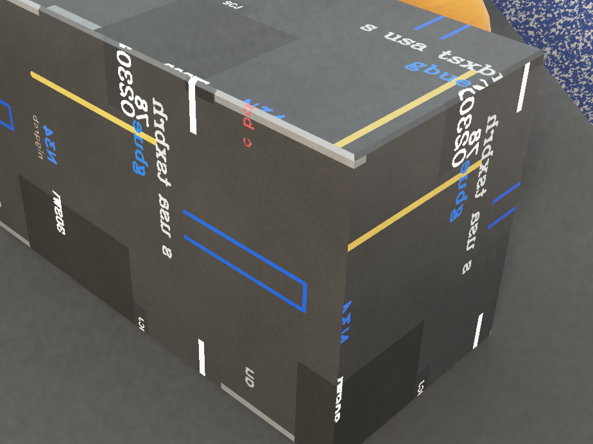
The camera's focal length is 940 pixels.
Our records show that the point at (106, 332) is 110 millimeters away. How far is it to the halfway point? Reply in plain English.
That comes to 55 millimeters.
